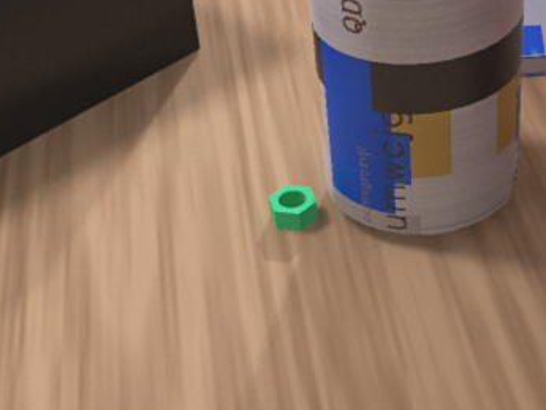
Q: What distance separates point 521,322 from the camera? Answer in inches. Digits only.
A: 16
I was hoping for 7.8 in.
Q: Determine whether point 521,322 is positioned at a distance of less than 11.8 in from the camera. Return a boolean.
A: false
